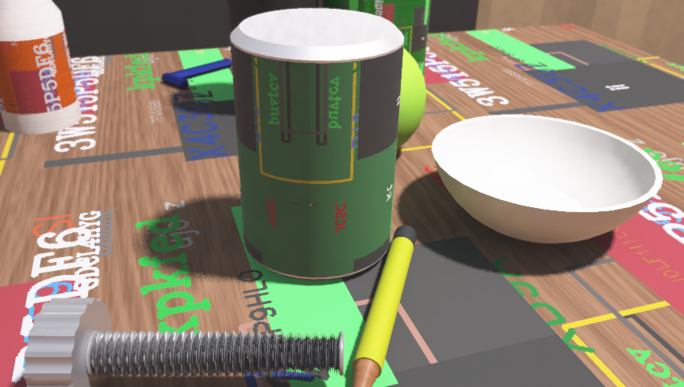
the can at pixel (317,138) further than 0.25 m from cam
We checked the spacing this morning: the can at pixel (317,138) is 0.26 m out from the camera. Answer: Yes
